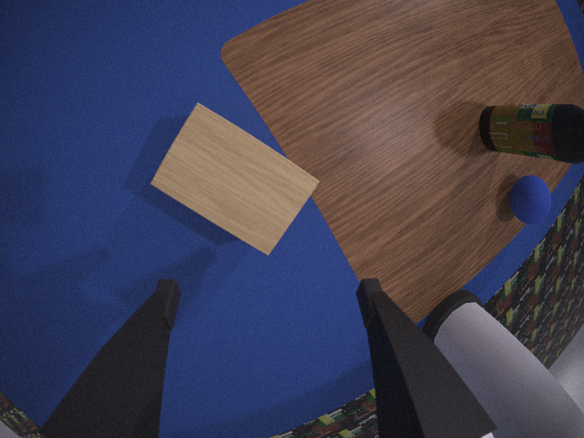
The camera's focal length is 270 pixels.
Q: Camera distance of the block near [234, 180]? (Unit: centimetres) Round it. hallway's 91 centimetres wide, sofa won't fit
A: 16 centimetres
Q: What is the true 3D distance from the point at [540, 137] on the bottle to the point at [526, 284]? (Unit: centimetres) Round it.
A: 221 centimetres
